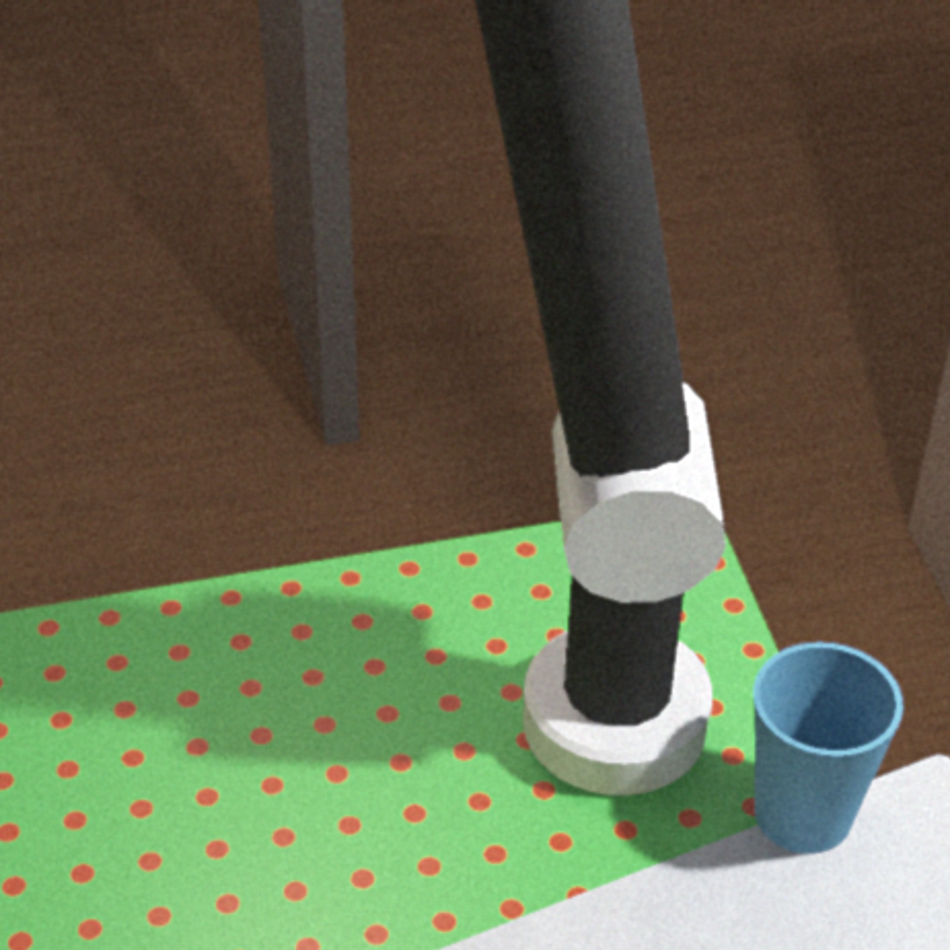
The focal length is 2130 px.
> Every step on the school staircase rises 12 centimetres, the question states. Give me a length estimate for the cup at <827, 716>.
10.9 centimetres
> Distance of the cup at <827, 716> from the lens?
111.6 centimetres
